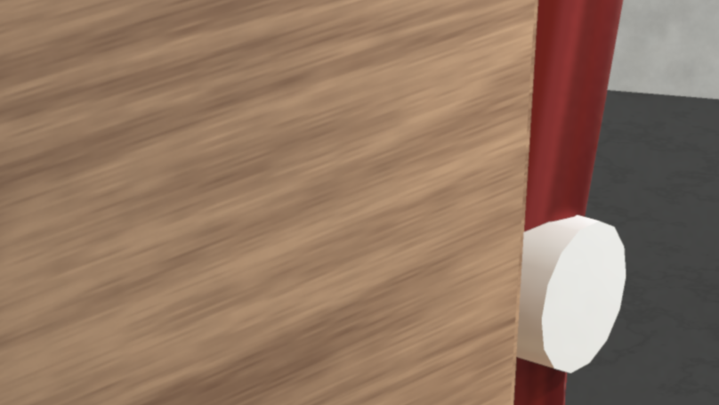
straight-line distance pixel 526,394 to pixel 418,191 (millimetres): 253
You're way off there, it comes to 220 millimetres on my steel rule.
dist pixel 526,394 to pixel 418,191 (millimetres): 220
